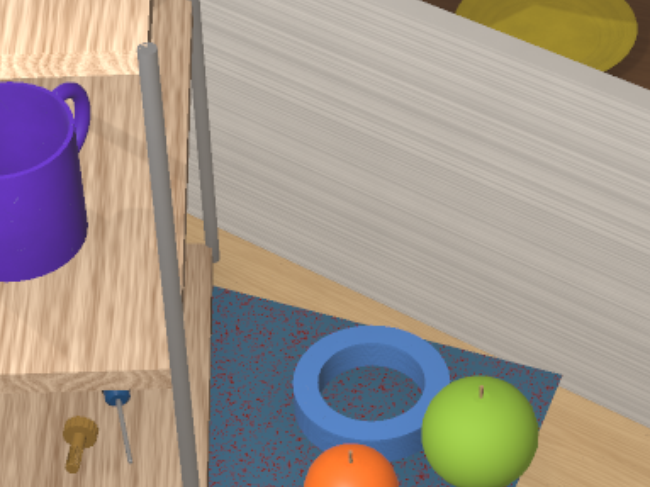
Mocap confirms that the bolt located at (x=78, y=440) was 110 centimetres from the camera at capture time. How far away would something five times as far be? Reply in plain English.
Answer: That would be 550 centimetres.
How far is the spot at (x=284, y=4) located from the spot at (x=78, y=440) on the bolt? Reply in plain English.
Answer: A straight line from the spot at (x=78, y=440) on the bolt to the spot at (x=284, y=4) would be 31 centimetres long.
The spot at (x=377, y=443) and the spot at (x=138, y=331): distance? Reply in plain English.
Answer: The vector from the spot at (x=377, y=443) to the spot at (x=138, y=331) has a length of 21 centimetres.
